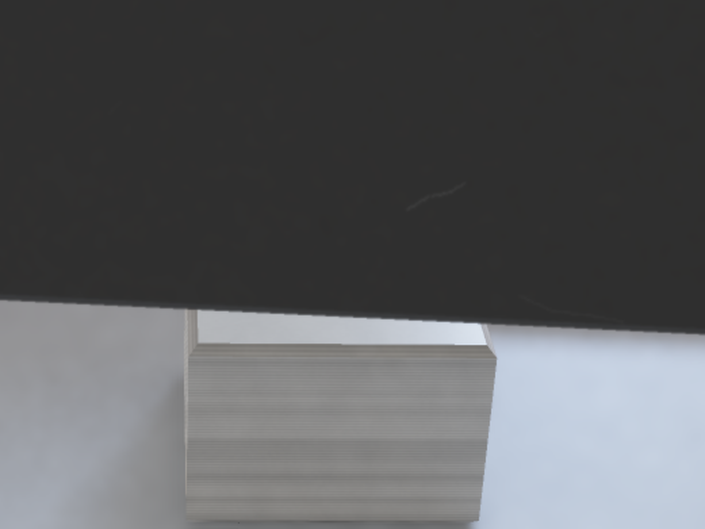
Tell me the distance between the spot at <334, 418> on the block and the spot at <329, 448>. Close to 0.2 inches.
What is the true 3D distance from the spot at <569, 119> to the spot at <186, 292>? 1.1 inches
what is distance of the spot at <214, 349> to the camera It's 9.3 inches away.
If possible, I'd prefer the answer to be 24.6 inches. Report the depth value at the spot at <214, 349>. Approximately 9.3 inches.
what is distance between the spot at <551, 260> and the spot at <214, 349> Close to 4.9 inches.
